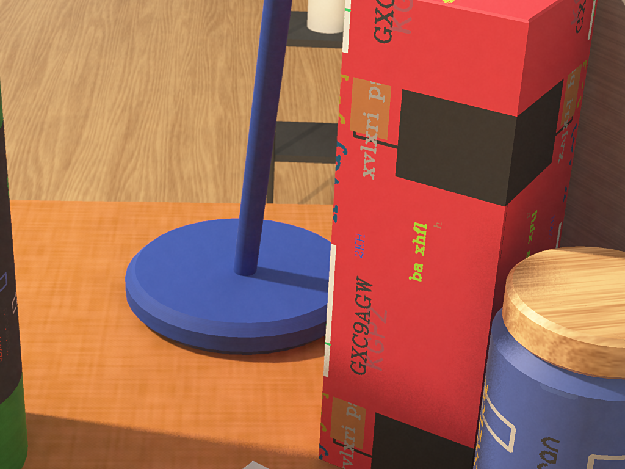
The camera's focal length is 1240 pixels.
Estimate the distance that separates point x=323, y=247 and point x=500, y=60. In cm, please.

26.2

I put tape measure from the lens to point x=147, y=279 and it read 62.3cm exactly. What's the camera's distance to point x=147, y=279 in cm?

62.3

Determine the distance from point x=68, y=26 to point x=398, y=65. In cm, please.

337.4

